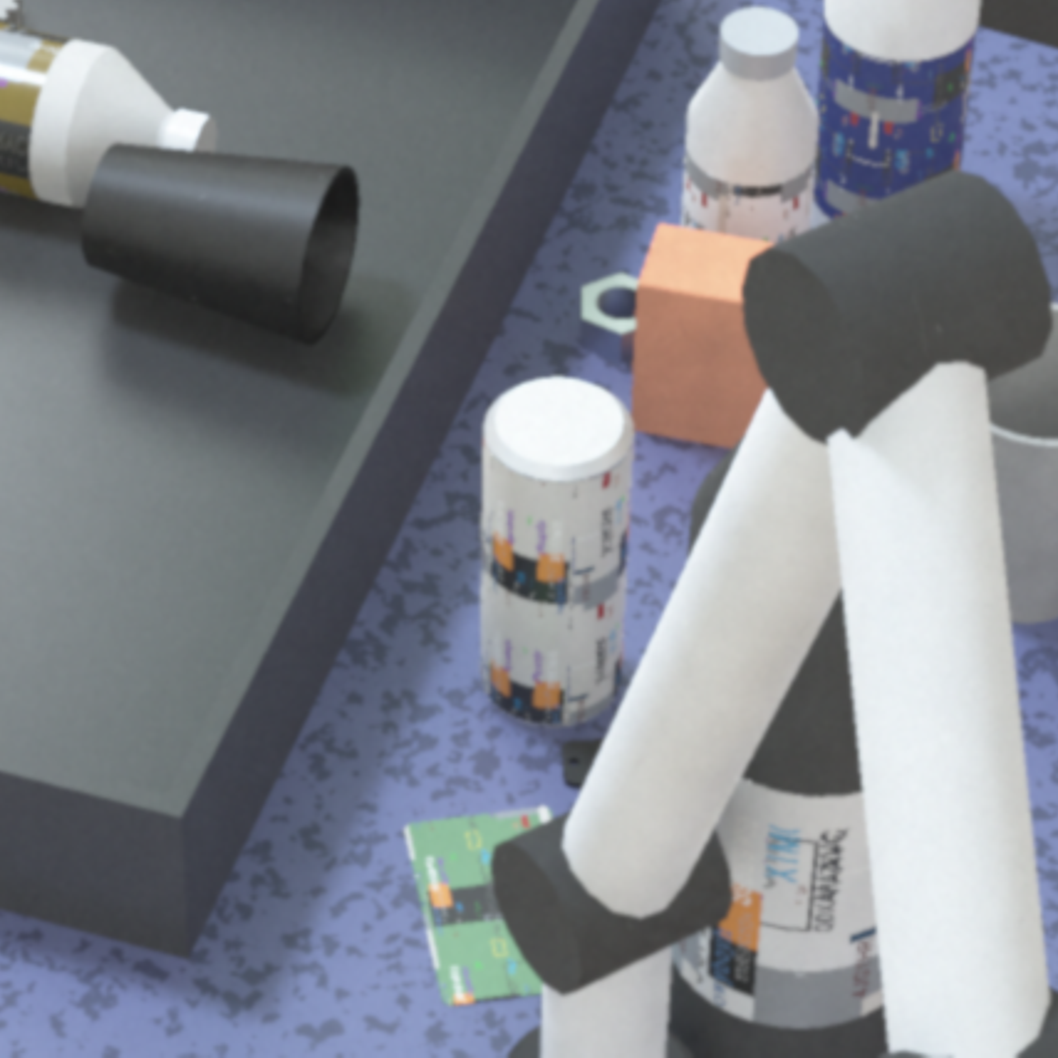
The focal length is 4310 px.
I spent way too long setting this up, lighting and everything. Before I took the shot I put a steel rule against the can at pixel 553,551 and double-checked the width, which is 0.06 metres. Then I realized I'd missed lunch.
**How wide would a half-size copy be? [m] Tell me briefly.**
That comes to 0.03 metres.

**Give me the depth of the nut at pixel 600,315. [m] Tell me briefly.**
Along the camera's viewing axis, the nut at pixel 600,315 is 2.02 metres out.

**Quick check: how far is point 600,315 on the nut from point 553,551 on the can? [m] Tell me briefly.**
Point 600,315 on the nut and point 553,551 on the can are 0.27 metres apart.

